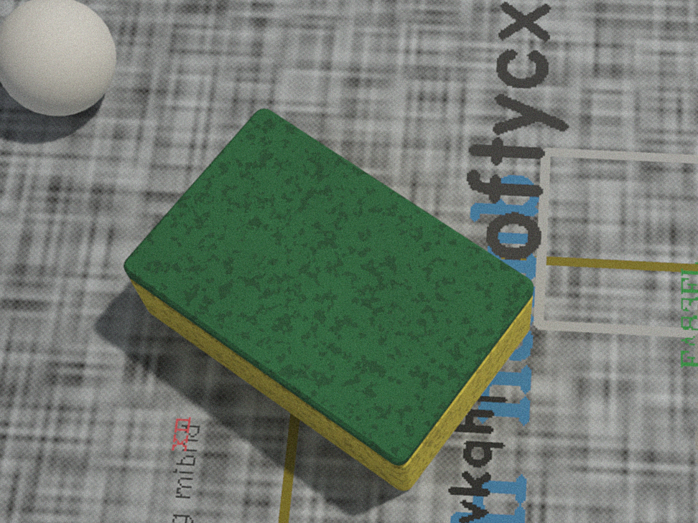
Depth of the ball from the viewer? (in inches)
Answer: ~18.1 inches
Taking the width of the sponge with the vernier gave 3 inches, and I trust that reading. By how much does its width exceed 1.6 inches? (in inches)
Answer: 1.4 inches
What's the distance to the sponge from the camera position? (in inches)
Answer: ~17.1 inches
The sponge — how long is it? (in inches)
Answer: ~4.4 inches
